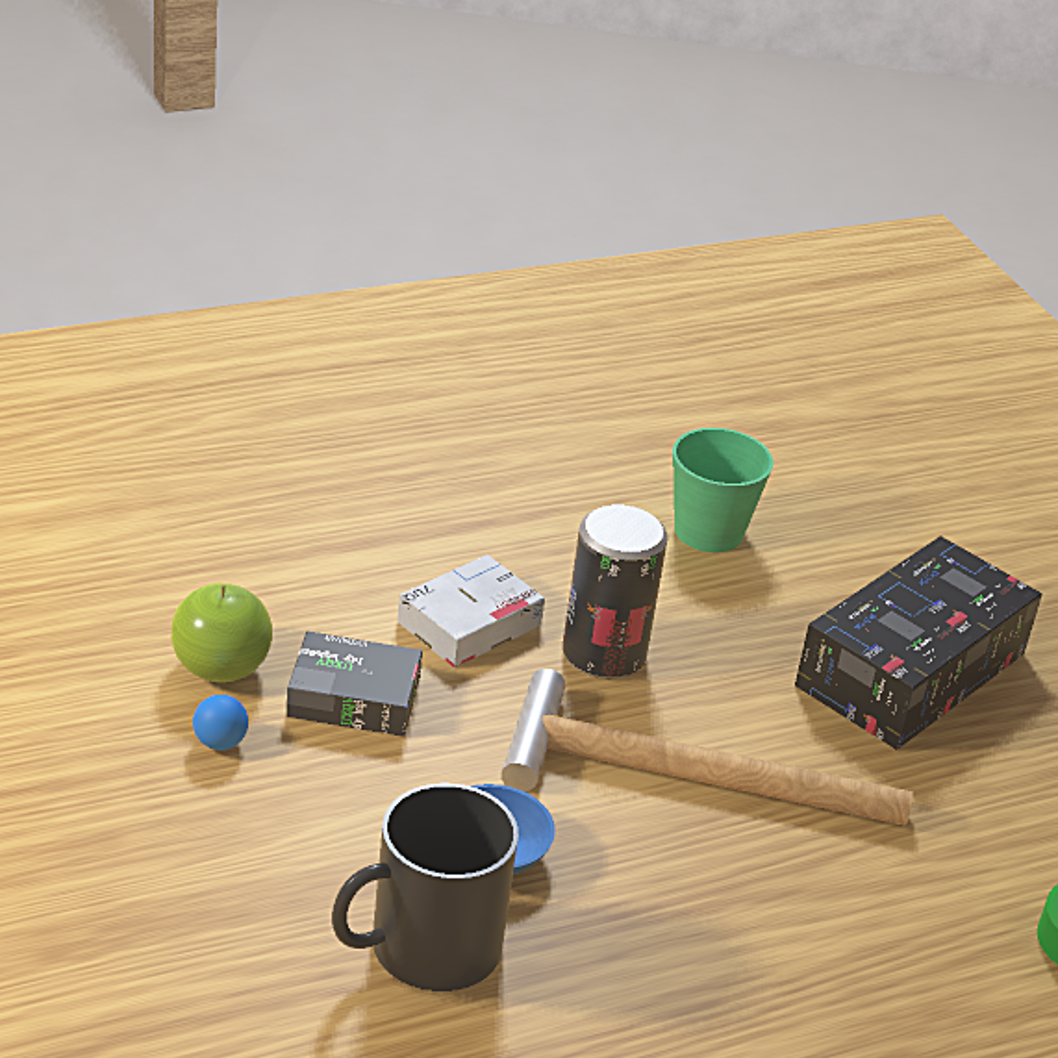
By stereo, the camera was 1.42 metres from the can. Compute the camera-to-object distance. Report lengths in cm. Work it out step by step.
Distance from the camera: about 142.0 cm (from the question)
Answer: 142.0 cm
